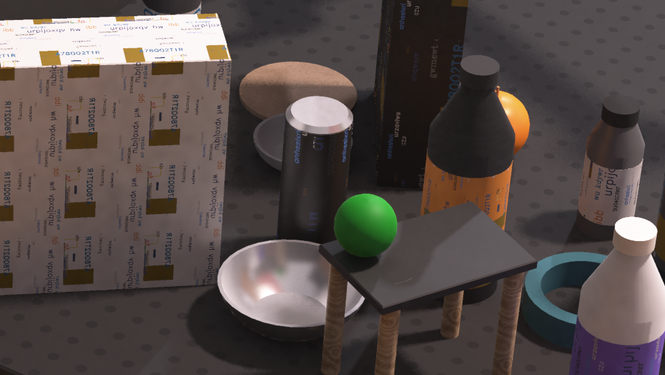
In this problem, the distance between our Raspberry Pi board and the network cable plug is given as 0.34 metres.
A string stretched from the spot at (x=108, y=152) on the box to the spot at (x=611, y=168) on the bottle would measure 0.42 metres.
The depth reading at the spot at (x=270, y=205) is 2.38 metres.
